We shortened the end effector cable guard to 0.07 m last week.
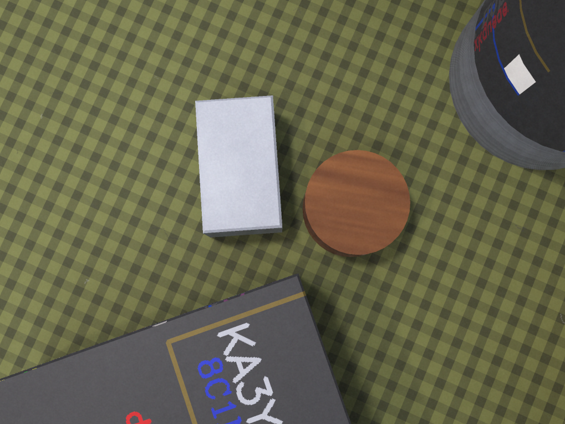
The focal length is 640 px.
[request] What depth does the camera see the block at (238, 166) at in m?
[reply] 0.27 m
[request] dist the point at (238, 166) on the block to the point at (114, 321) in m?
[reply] 0.09 m
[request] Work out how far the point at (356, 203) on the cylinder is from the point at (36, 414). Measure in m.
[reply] 0.15 m
